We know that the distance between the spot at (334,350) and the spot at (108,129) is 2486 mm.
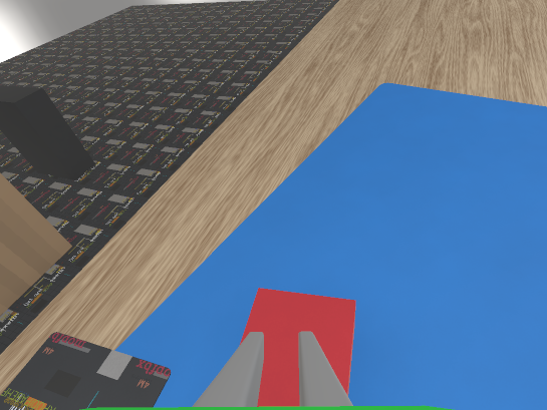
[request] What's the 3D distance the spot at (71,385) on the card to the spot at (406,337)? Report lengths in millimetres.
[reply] Approx. 180 mm.
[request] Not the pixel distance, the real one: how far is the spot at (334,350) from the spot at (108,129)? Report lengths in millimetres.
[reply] 2486 mm.
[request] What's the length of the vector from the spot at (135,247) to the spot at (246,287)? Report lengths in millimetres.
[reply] Approx. 99 mm.
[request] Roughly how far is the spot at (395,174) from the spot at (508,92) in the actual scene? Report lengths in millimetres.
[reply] Approx. 185 mm.
